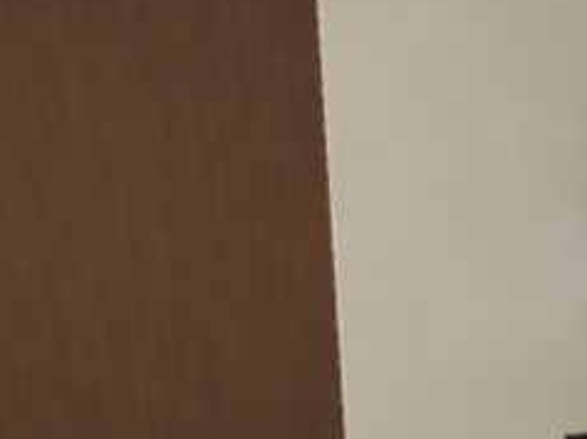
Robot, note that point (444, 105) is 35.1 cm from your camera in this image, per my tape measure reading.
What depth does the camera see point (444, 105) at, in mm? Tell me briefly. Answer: Point (444, 105) has a depth from the camera of 351 mm.
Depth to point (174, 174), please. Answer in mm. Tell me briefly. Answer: Seen from the camera, point (174, 174) lies at a depth of 1229 mm.
